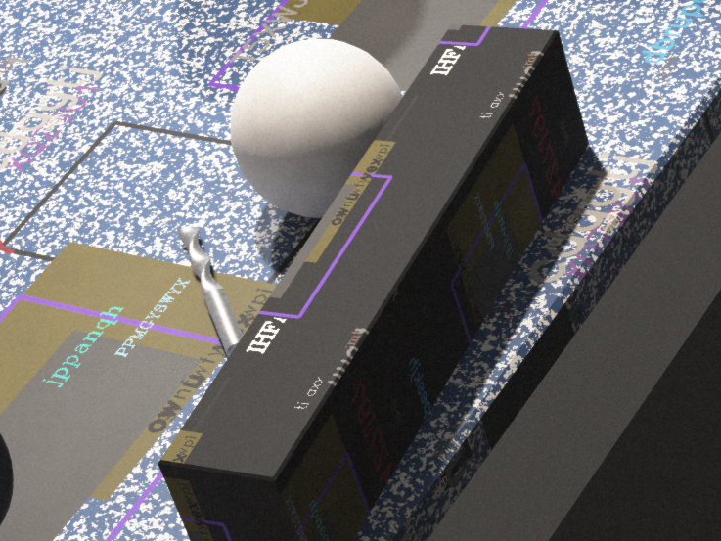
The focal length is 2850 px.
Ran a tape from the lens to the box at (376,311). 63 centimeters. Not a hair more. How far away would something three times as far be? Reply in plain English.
That comes to 189 centimeters.
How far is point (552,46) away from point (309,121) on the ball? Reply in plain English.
Straight line: 6.2 centimeters.
